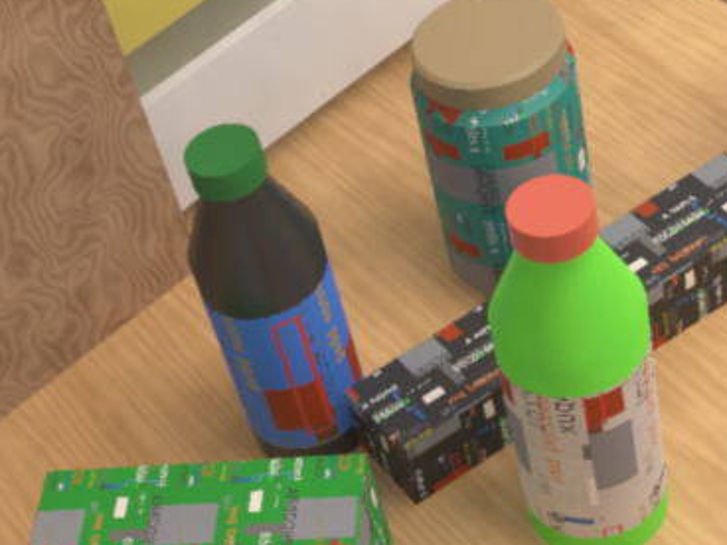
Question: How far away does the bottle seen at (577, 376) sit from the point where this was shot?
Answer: around 616 millimeters

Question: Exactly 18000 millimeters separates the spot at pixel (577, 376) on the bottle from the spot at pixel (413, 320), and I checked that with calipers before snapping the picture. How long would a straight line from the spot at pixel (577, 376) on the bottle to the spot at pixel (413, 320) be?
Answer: It looks closer to 198 millimeters, so I'd double-check that 18000 millimeters.

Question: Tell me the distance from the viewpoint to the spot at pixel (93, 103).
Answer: around 766 millimeters

